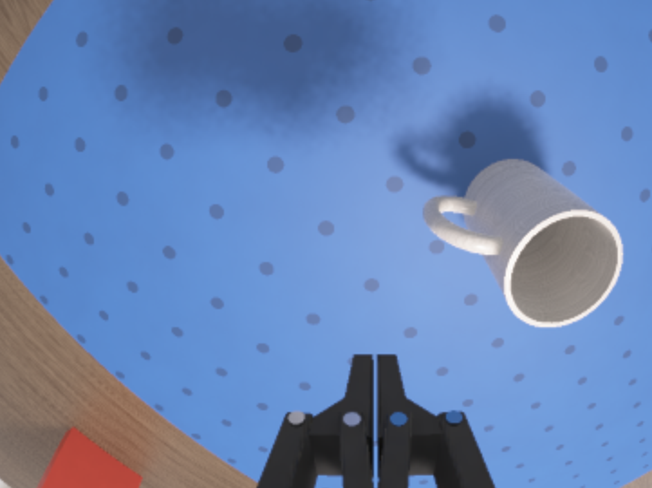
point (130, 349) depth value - 343 millimeters
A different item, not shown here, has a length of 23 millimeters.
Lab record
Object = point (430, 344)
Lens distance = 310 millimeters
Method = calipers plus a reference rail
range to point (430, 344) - 310 millimeters
